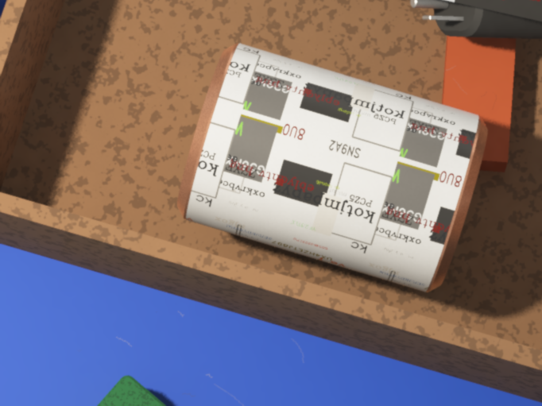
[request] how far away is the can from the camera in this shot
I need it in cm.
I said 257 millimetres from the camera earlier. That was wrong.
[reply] 90 cm
